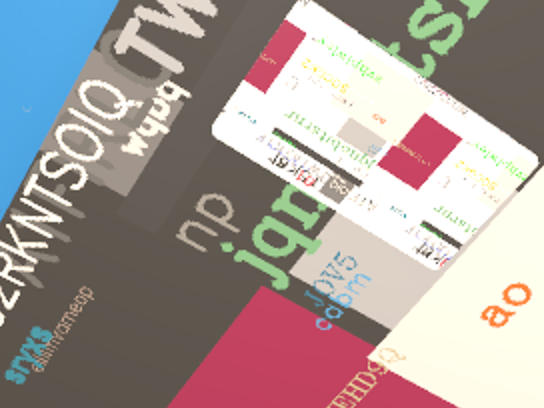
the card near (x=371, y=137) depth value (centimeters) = 28.9
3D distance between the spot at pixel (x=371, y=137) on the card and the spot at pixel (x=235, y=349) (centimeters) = 10.2
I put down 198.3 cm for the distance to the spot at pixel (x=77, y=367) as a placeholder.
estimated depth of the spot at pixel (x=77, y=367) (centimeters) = 36.5
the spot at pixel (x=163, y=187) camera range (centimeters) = 31.3
